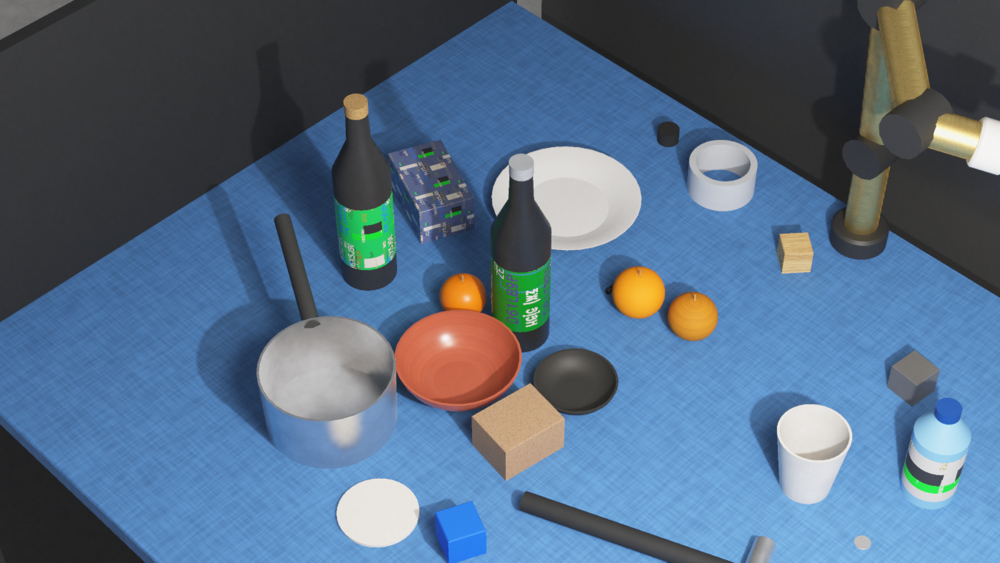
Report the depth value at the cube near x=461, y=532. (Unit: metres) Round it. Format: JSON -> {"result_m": 2.1}
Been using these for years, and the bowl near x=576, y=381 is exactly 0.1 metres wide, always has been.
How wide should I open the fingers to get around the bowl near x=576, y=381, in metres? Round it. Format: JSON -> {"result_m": 0.1}
